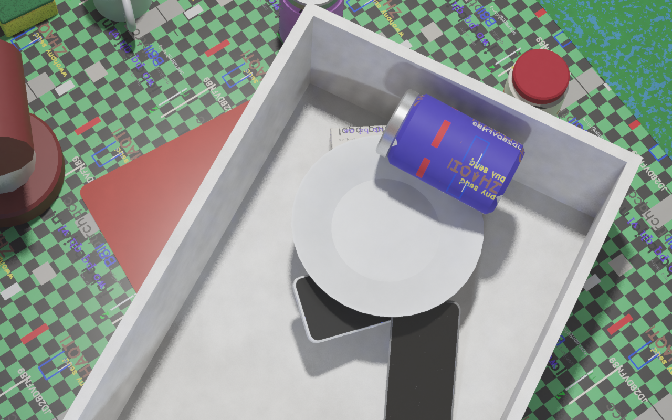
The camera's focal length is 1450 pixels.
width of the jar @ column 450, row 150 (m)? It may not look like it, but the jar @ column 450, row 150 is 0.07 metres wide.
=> 0.07 metres wide.
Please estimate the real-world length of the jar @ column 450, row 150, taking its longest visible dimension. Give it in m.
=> 0.12 metres end to end.
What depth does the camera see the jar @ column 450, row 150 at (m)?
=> It's 1.28 metres away.
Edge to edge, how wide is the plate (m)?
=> 0.17 metres wide.
